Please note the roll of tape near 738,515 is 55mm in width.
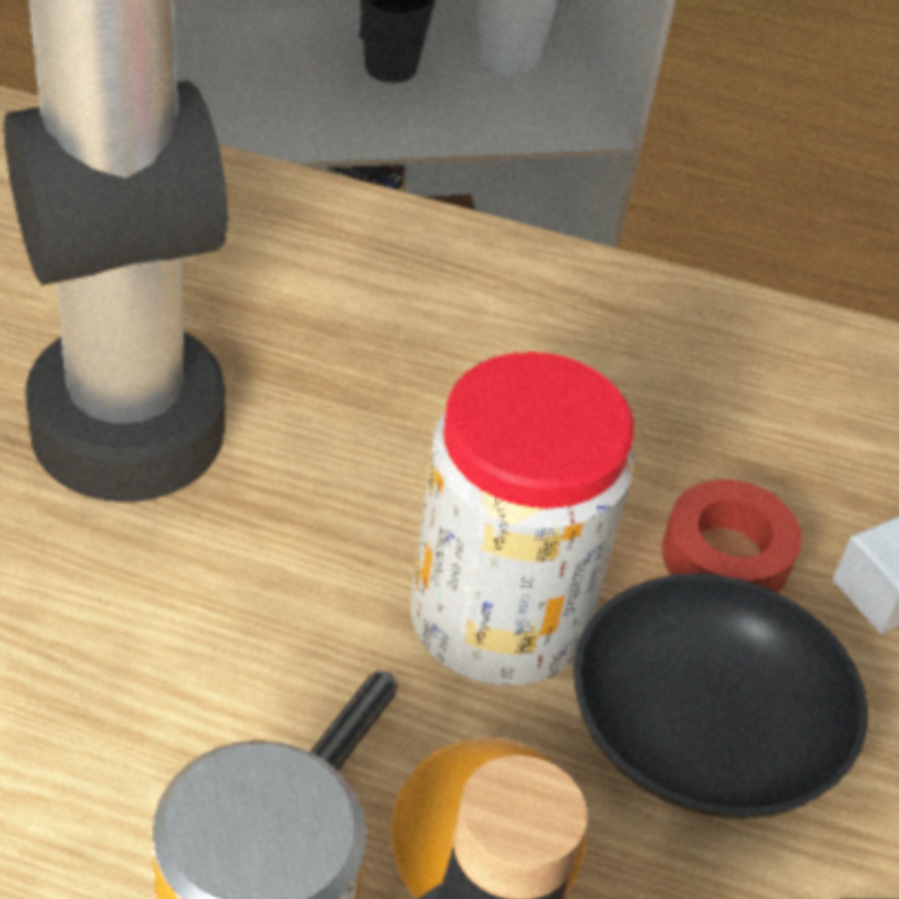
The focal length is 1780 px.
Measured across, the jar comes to 72mm.
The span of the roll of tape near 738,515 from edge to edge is 55mm.
